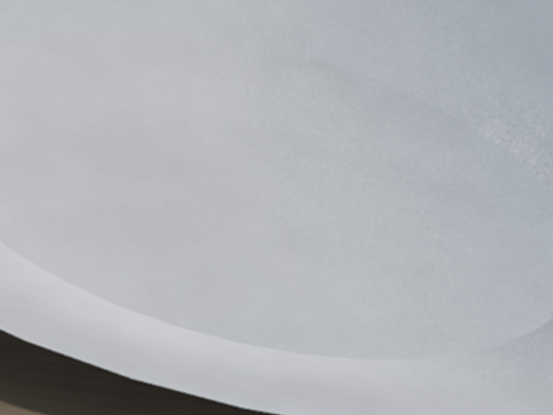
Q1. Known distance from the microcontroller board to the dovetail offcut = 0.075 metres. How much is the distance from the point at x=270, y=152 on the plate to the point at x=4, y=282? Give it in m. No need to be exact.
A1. 0.11

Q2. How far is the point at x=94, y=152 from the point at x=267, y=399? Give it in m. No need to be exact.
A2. 0.12

